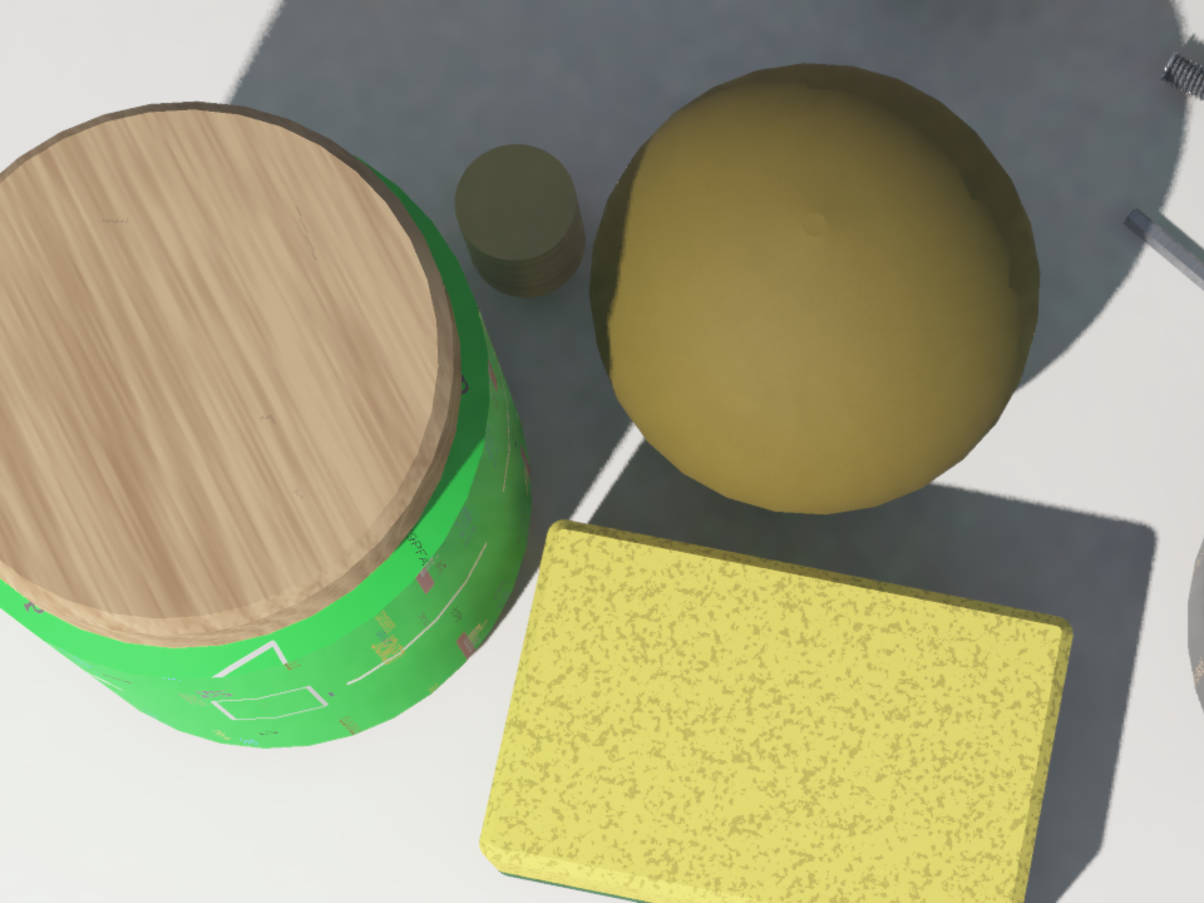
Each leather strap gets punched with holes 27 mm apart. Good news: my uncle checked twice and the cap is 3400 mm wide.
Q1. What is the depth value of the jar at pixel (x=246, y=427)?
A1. 463 mm

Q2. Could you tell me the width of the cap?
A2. That 3400 mm doesn't fit this picture. I'd estimate 20 mm.

